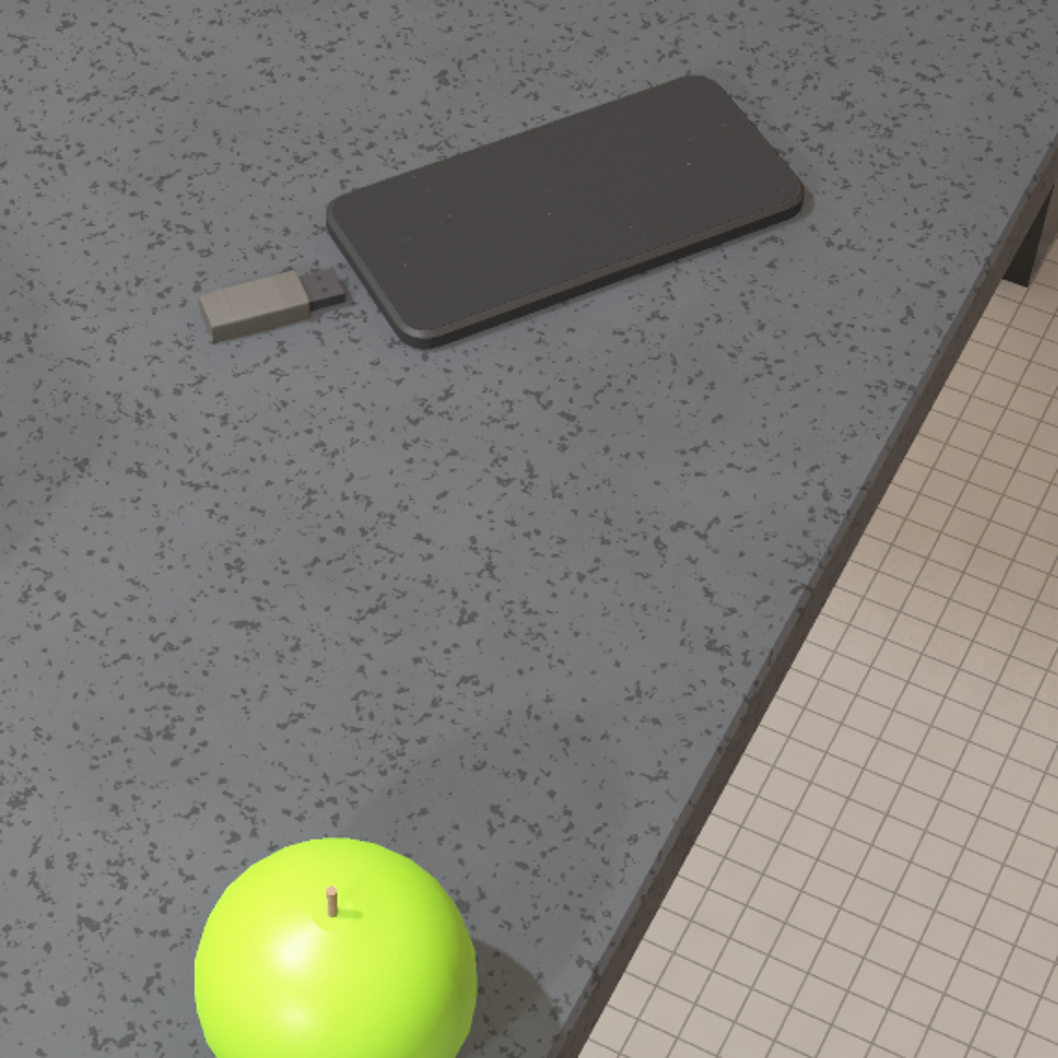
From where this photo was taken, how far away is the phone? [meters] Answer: Approximately 0.84 m.
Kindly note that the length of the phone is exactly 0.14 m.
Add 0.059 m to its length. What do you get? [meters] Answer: 0.199 m.
